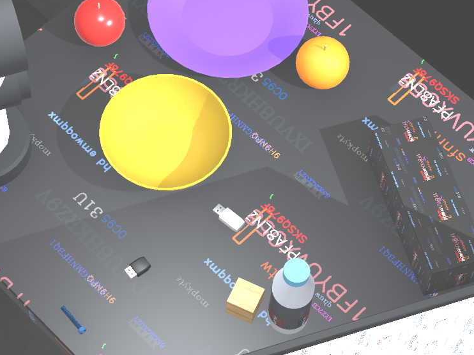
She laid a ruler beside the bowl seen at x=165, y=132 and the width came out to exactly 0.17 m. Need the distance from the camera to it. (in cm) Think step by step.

Actual span ≈ 17.0 cm (given)
Endpoints: (99, 132), (231, 132)
Span in the image = 231 - 99 = 132 px
Focal length ≈ 1490 px
Distance = focal length × actual span / span in the image = 1490 × 17.0 / 132 = 191.9 cm
